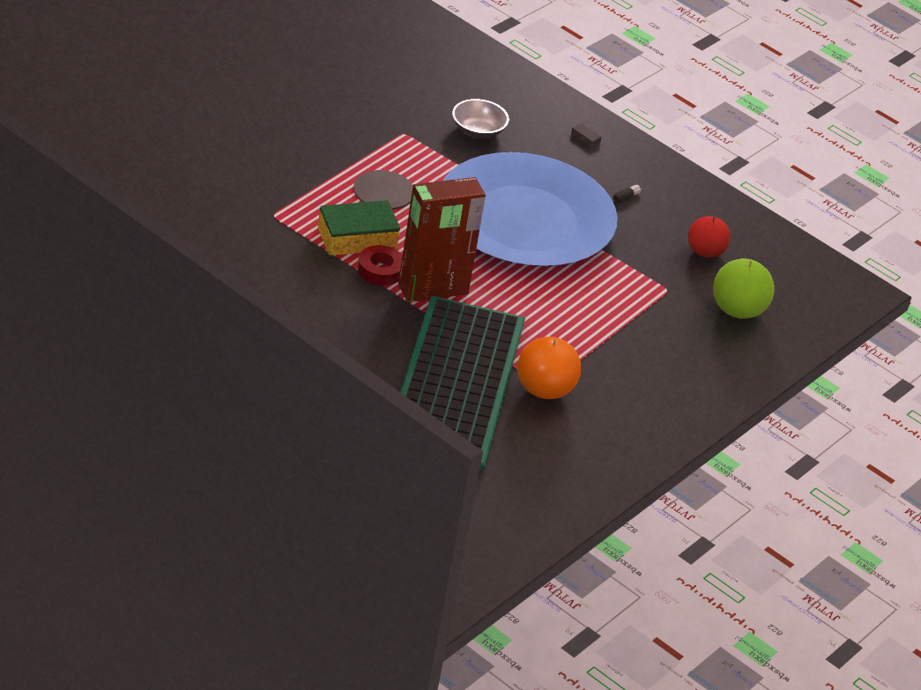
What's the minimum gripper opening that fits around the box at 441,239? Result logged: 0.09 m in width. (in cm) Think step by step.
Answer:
Actual size = 9.0 cm (your figure)
No estimate is needed, so the answer is 9.0 cm.
